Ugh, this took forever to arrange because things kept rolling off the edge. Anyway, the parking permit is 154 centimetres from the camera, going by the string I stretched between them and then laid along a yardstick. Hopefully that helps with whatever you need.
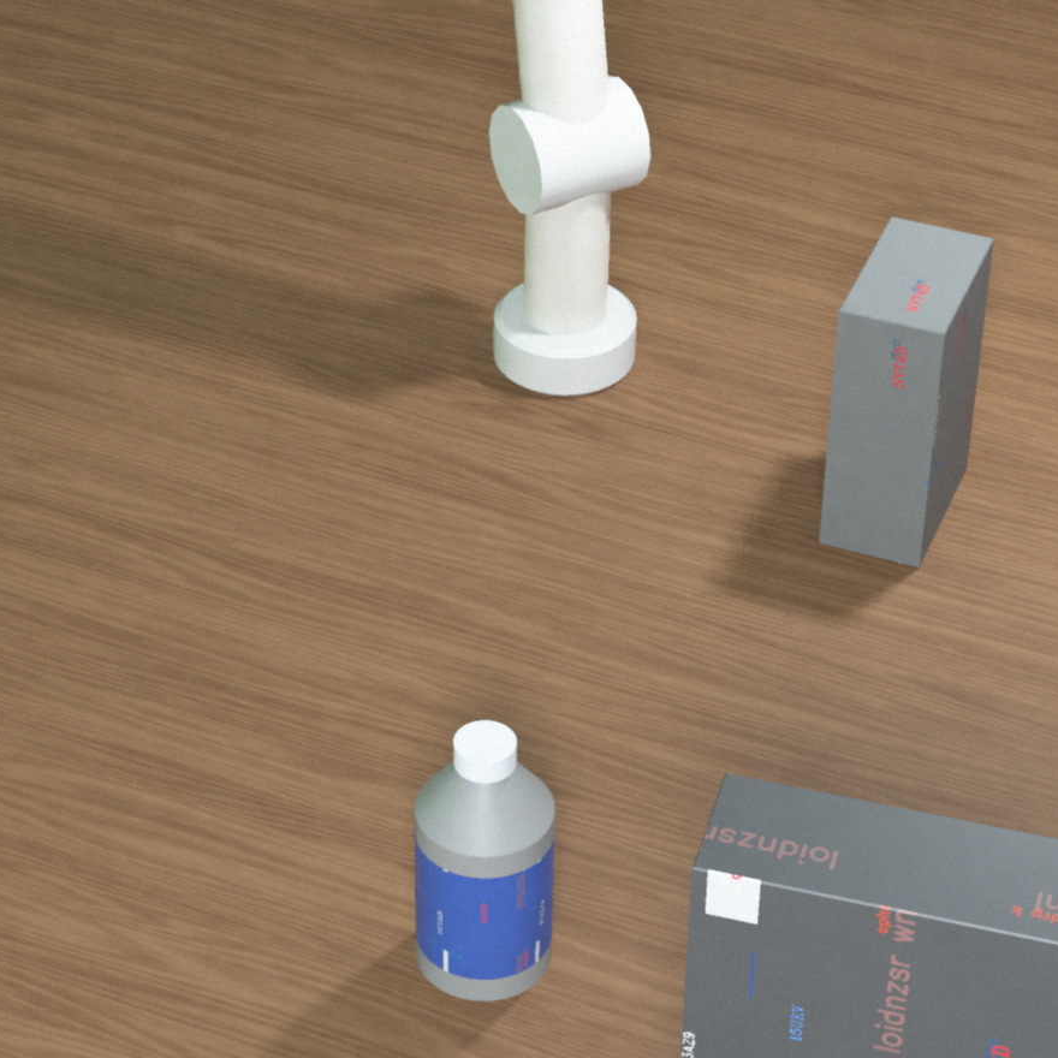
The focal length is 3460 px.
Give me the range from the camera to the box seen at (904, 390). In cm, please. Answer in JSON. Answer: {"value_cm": 190}
